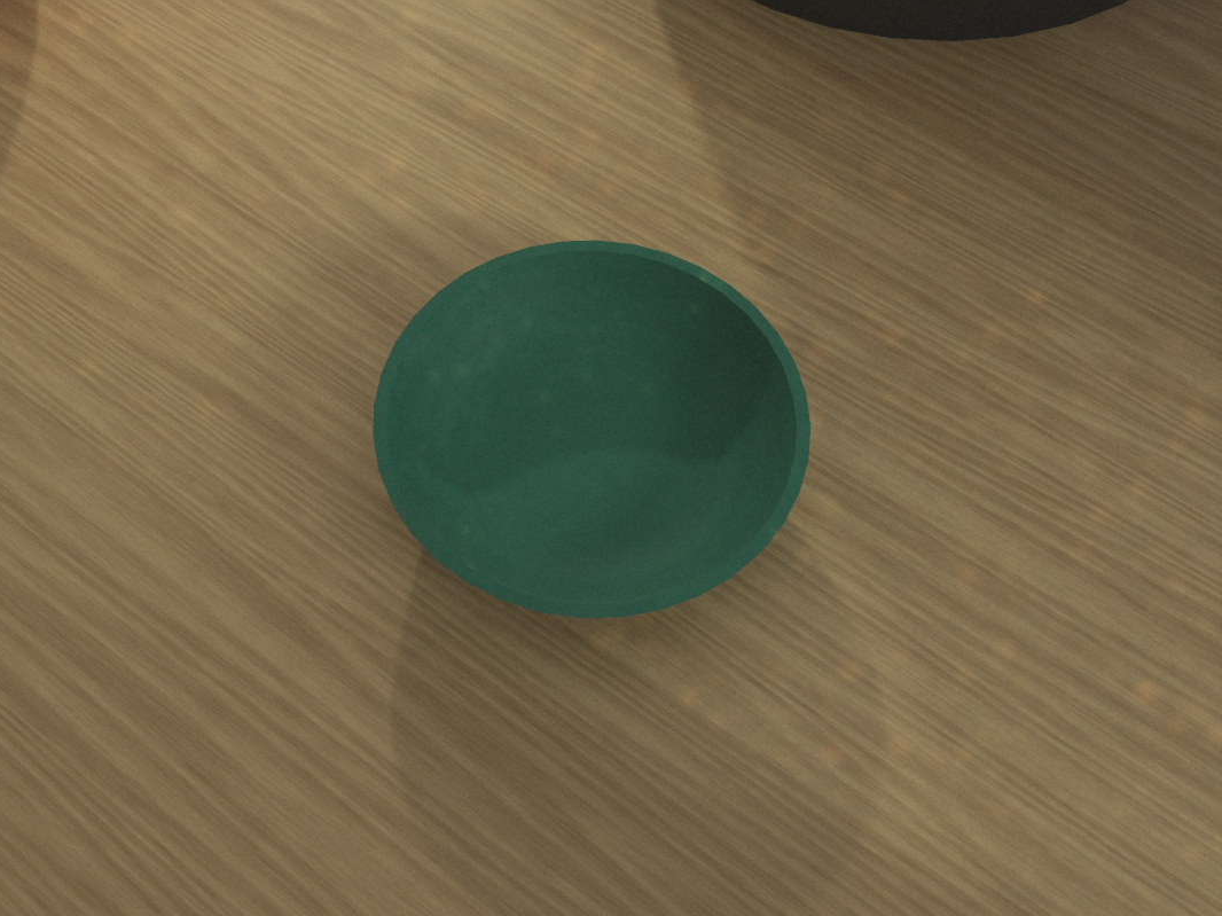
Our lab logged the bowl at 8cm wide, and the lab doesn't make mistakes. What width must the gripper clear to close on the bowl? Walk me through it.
Real size ~ 8.0 cm, as given
No estimate is needed, so the answer is 8.0 cm.
